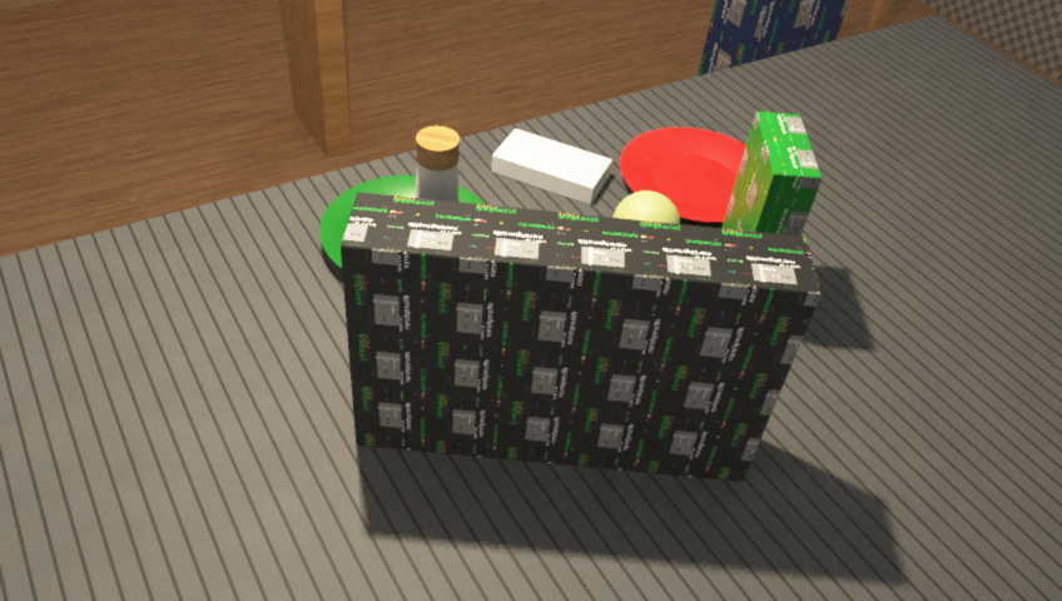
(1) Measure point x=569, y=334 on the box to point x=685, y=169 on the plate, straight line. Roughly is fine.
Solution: approx. 18 inches
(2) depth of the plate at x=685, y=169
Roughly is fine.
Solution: approx. 41 inches
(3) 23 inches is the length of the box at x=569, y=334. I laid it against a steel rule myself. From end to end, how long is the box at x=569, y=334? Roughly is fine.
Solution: 23 inches
